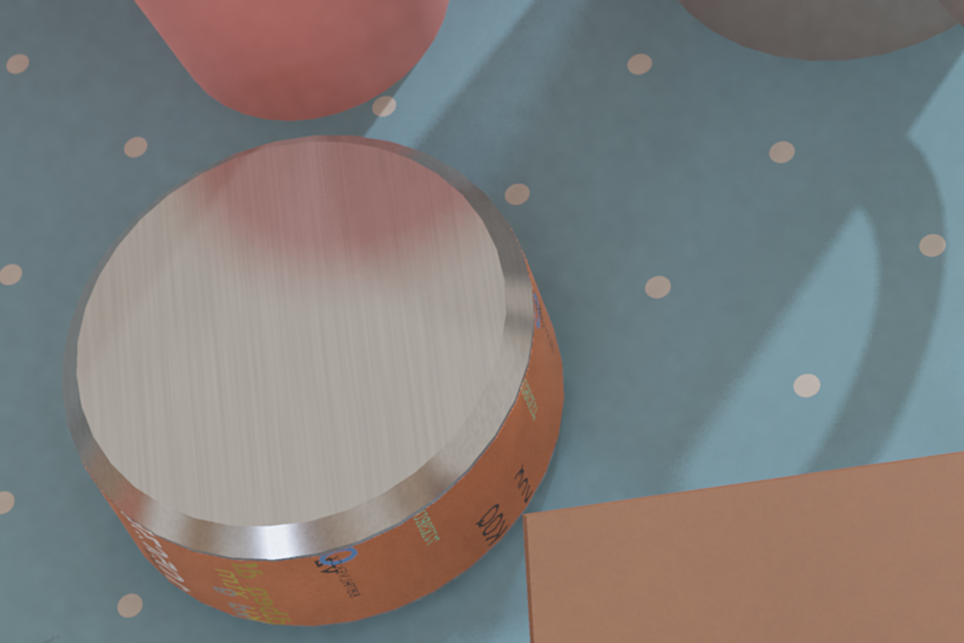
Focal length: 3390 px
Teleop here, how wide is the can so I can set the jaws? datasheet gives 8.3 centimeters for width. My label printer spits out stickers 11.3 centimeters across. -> 8.3 centimeters
